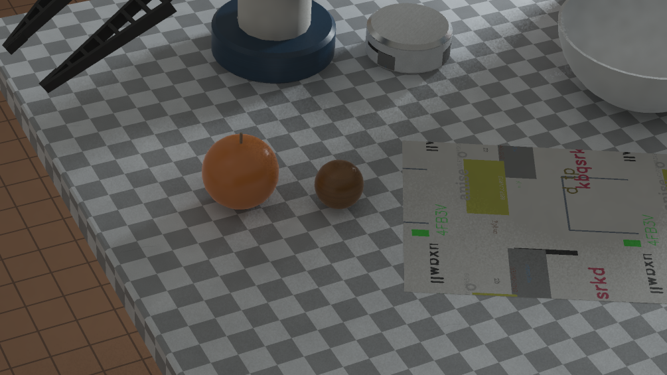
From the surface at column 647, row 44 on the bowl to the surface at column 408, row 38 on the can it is 0.25 m.
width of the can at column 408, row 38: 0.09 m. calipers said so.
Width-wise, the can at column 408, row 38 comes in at 0.09 m.
